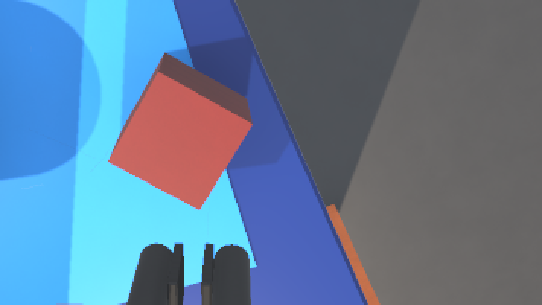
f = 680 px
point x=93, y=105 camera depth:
309 millimeters
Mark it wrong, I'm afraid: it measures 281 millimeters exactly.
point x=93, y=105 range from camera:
281 millimeters
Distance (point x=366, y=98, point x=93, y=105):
761 millimeters
